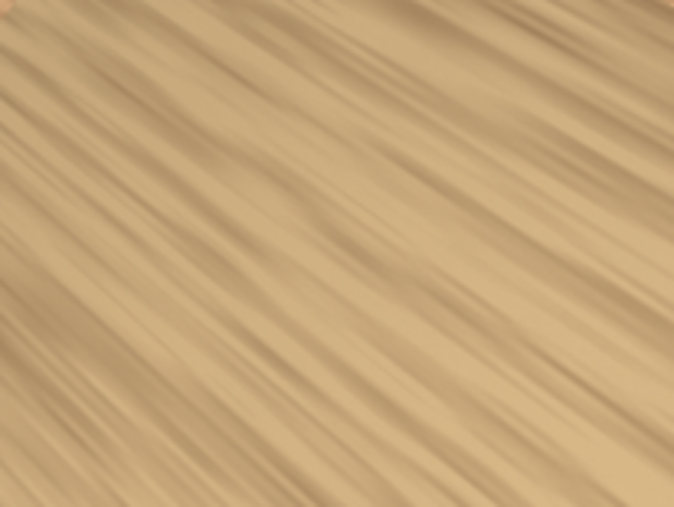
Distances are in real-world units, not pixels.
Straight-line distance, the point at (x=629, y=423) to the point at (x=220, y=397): 0.062 m.
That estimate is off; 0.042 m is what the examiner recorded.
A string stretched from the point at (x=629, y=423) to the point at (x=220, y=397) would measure 0.042 m.
